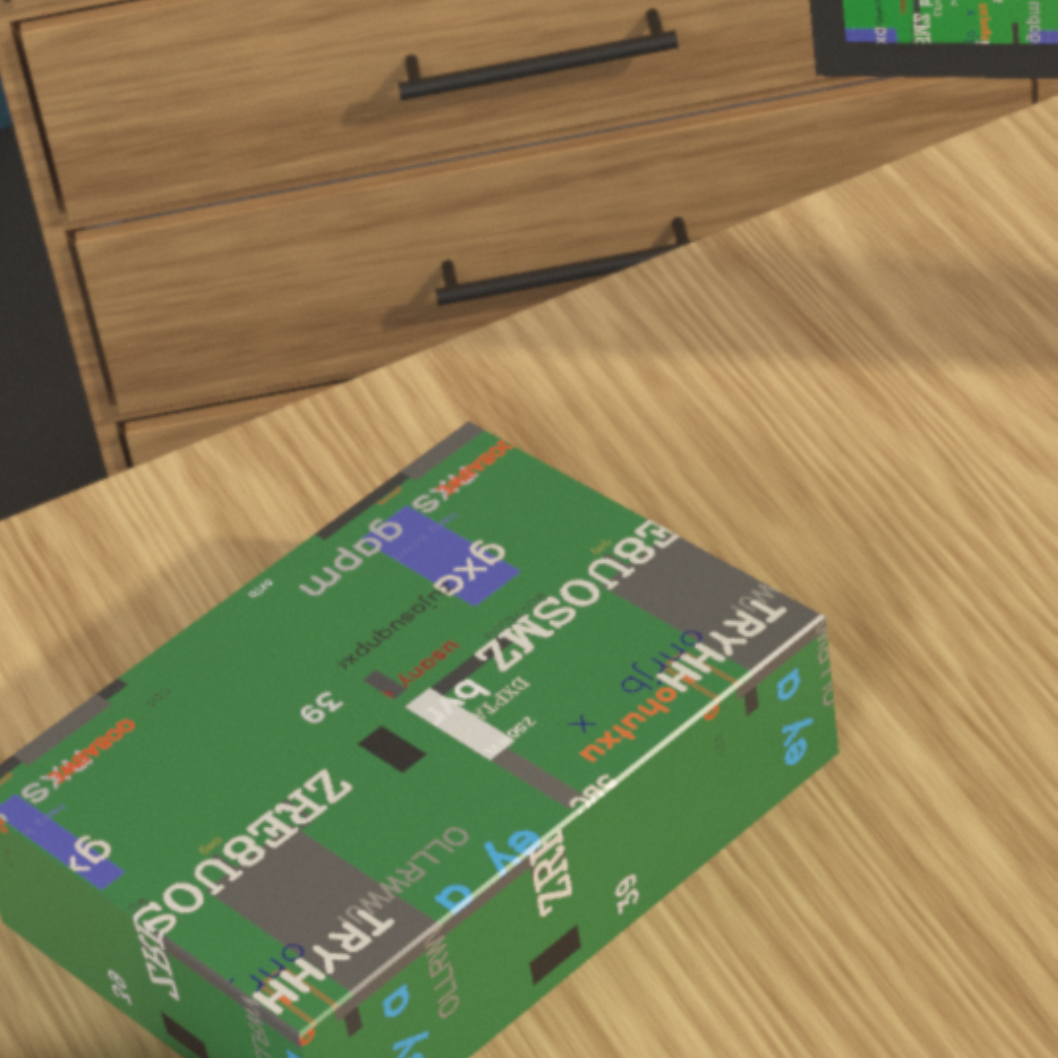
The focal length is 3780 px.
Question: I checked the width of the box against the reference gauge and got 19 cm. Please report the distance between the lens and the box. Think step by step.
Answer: True size ≈ 19.0 cm, as given
Edges: (117, 1006), (683, 540)
Size in pixels = sqrt((683 - 117)^2 + (1006 - 540)^2) = 733 px
Distance from the camera = focal length * true size / size in pixels = 3780 * 19.0 / 733 = 98.0 cm
